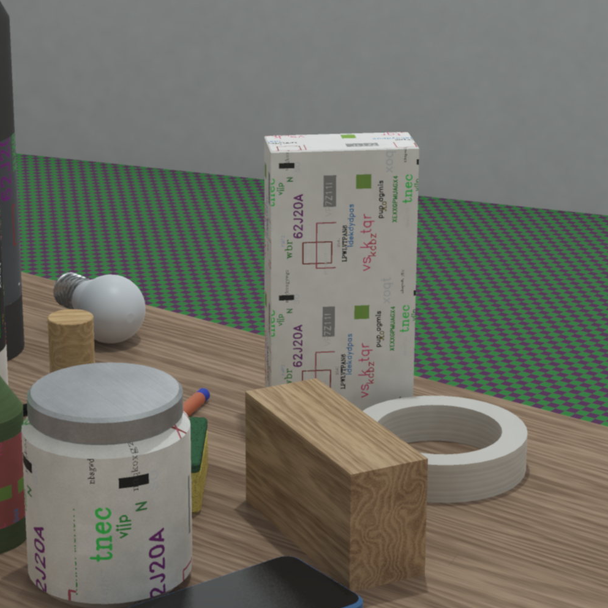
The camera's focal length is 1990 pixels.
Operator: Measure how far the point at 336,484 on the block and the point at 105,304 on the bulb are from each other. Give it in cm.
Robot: about 37.4 centimetres
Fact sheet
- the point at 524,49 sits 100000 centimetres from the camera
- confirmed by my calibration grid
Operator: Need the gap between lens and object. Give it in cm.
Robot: I think there's been a mix-up: it looks like 390.4 centimetres, not 100000 centimetres.
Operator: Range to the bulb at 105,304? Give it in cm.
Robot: about 137 centimetres
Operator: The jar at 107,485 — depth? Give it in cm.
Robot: about 100 centimetres
